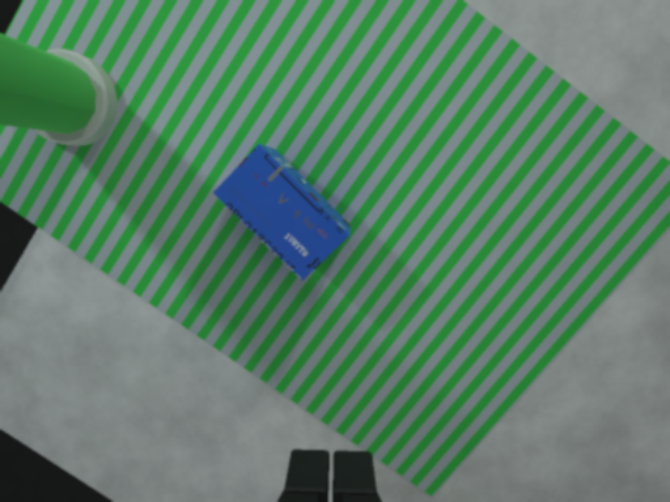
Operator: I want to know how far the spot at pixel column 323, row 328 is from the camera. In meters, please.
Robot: ~0.476 metres
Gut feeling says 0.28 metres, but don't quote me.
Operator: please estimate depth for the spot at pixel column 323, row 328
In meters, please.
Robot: ~0.476 metres
